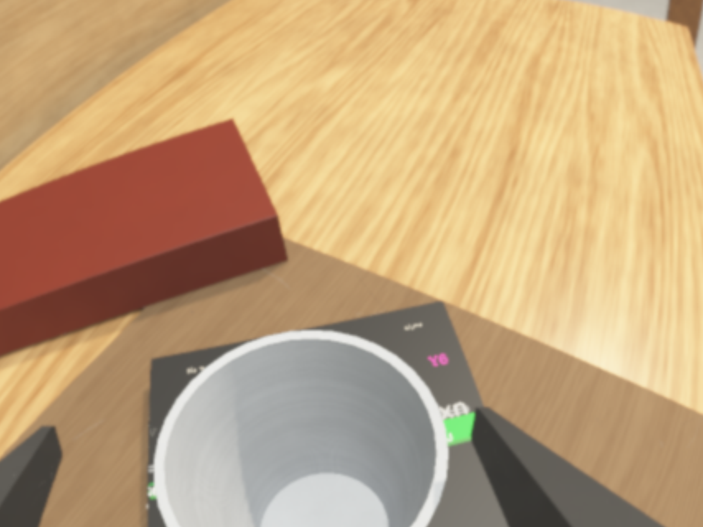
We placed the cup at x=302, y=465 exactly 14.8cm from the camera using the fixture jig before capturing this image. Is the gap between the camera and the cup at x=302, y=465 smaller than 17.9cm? Yes.
